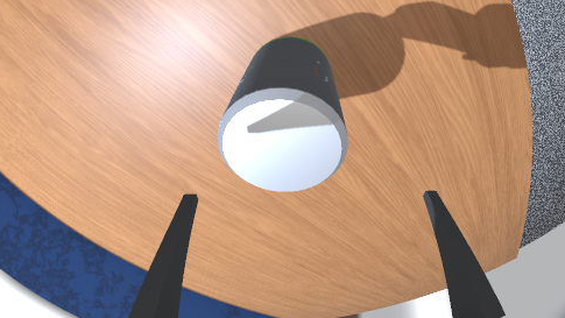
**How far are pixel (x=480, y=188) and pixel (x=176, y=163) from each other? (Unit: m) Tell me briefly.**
It comes to 0.45 metres.

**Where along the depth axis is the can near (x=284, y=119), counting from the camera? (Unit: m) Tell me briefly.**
I'd say 0.12 metres.

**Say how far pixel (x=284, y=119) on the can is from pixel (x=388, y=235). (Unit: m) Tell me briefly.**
About 0.364 metres.

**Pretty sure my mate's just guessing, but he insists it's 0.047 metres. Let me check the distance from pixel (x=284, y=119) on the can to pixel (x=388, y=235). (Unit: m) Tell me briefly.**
Roughly 0.364 metres.

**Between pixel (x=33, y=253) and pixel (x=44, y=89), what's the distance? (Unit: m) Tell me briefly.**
Roughly 0.518 metres in a straight line.

